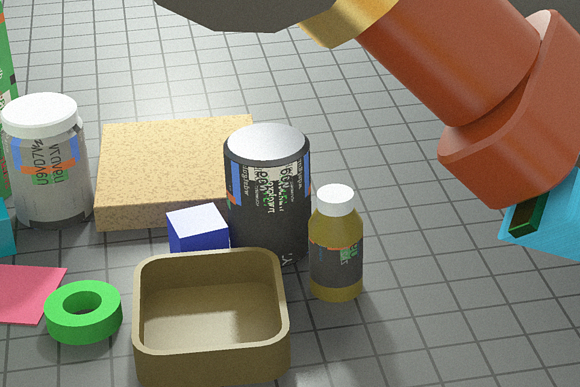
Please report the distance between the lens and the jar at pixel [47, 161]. ~0.969 meters
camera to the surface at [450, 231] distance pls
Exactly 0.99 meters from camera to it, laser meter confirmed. 0.99 meters
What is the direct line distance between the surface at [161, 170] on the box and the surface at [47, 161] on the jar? ~0.121 meters
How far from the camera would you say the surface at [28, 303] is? ~0.914 meters
